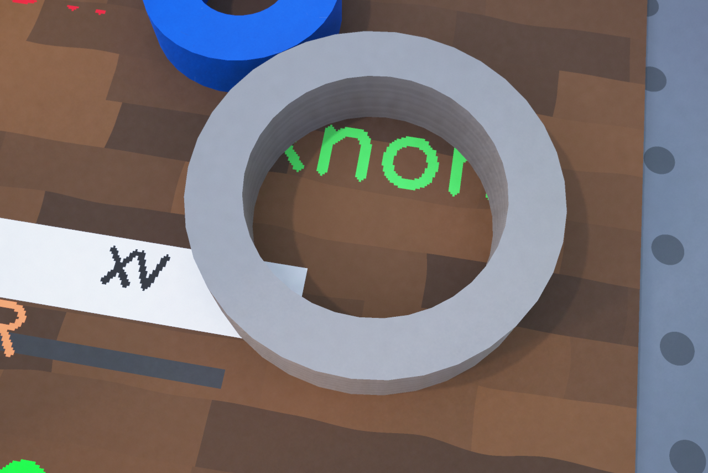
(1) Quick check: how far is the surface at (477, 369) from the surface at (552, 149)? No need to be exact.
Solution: 7 centimetres.
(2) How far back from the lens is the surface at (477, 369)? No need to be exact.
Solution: 21 centimetres.
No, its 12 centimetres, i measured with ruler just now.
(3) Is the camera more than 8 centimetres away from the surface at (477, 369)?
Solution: Yep.
